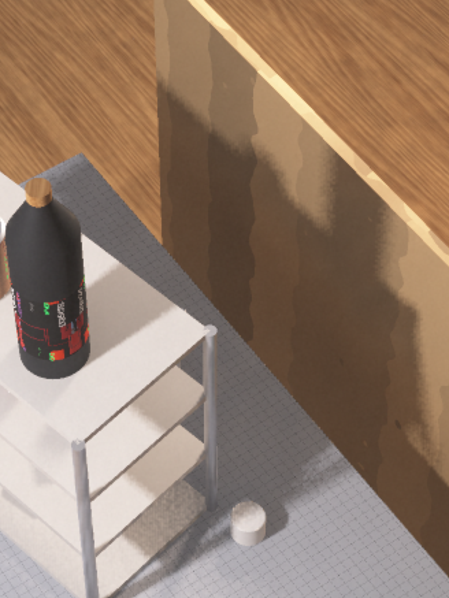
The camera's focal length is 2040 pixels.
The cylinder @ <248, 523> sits 281 cm from the camera.
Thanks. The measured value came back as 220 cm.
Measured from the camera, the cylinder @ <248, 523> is 220 cm away.
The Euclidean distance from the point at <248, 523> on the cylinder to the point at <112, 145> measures 116 cm.
